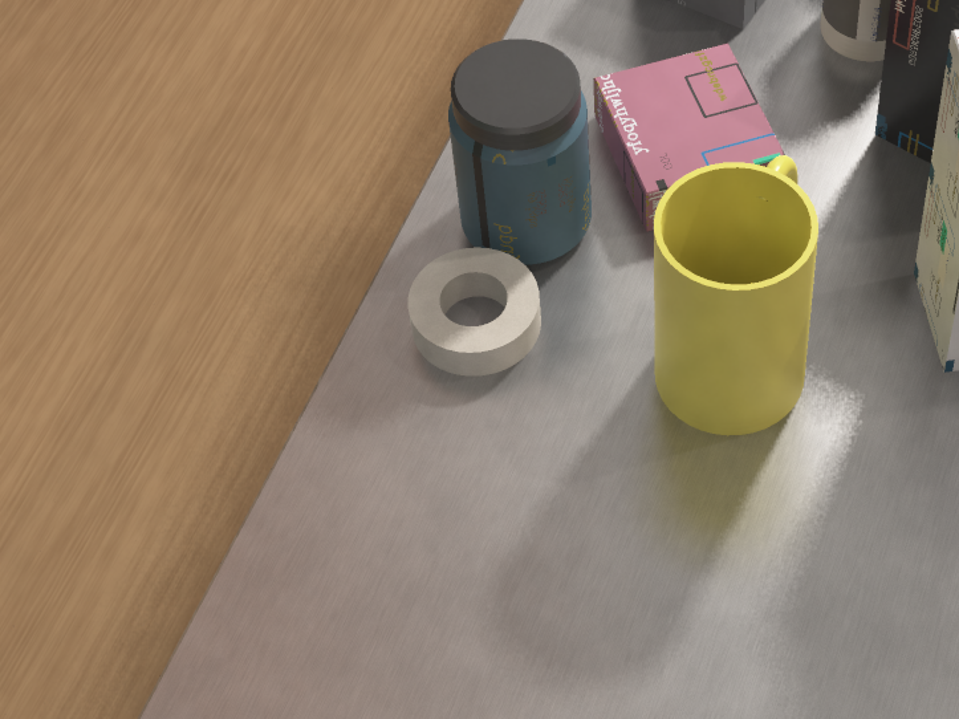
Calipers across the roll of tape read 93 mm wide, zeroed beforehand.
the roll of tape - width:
93 mm.
